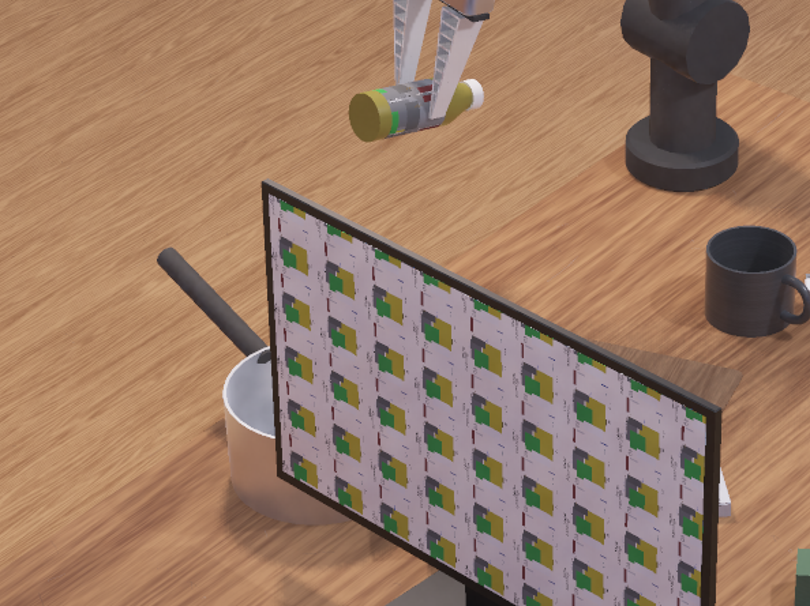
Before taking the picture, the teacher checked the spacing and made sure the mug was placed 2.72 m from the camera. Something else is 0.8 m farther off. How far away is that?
3.52 m
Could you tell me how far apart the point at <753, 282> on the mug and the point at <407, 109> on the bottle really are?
~0.31 m
